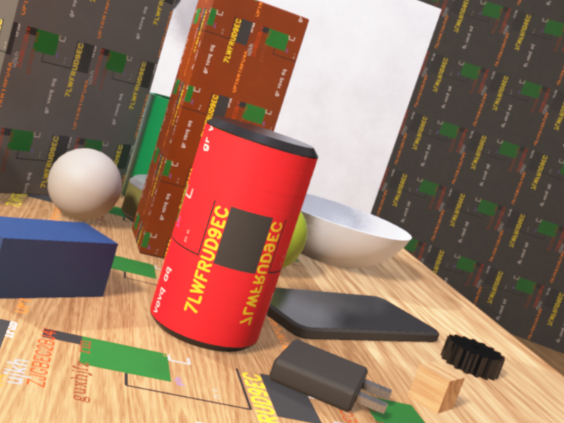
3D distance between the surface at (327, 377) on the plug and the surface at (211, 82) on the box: 24.2 centimetres
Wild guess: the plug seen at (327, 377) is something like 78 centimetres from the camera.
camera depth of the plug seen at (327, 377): 37.8 centimetres
